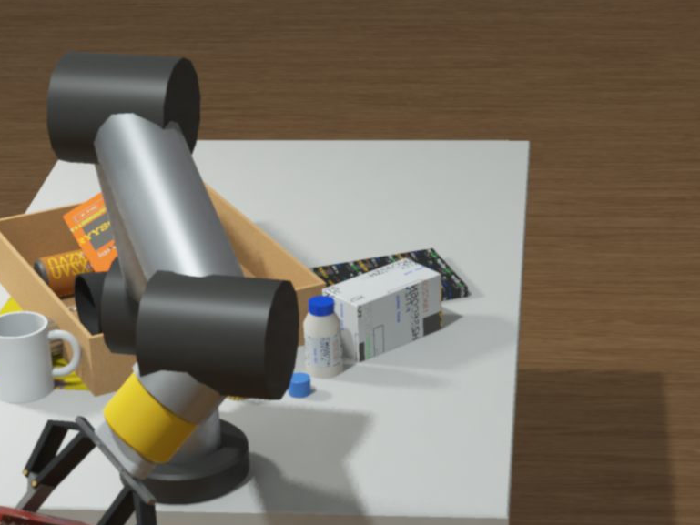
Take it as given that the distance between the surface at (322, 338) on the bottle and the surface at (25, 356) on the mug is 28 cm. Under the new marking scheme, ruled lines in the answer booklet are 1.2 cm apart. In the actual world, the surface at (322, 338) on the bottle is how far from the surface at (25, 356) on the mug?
28 cm
